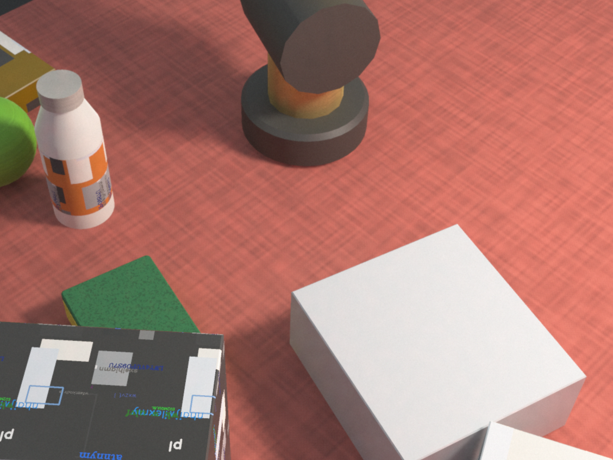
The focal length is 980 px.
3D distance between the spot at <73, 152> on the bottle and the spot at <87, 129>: 1.9 centimeters
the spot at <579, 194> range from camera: 77.6 centimeters
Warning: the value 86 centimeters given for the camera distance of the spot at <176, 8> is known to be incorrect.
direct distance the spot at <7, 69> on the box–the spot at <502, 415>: 49.9 centimeters
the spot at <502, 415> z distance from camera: 57.4 centimeters
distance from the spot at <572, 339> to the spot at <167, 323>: 28.1 centimeters
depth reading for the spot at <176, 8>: 92 centimeters
